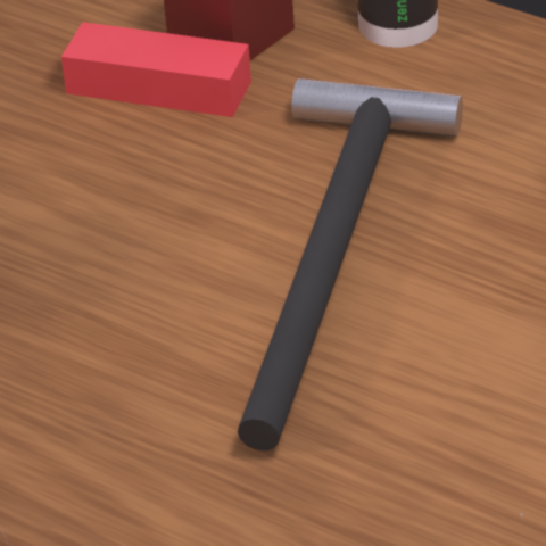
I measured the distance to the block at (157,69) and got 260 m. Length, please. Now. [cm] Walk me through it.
260 m can't be right, so I'll go by the picture.
Distance ≈ 167.2 cm
Edges: (63, 55), (251, 82)
Size in pixels = √((251 - 63)² + (82 - 55)²) = 190 px
Focal length ≈ 2480 px
Physical size = distance × size in pixels / focal length = 167.2 × 190 / 2480 = 12.8 cm
